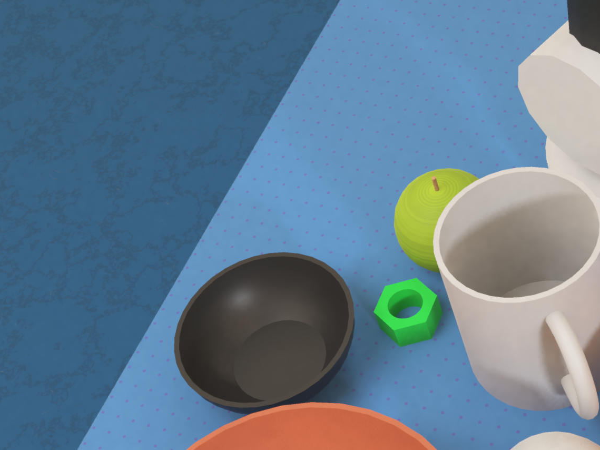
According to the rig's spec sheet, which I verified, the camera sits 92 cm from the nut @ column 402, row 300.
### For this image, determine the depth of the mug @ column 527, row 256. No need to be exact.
It's 89 cm away.

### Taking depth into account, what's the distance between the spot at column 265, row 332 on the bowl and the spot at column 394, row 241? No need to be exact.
I get 11 cm.

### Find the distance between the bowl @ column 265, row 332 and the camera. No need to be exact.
The camera is 94 cm from the bowl @ column 265, row 332.

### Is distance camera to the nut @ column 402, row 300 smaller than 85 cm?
No.

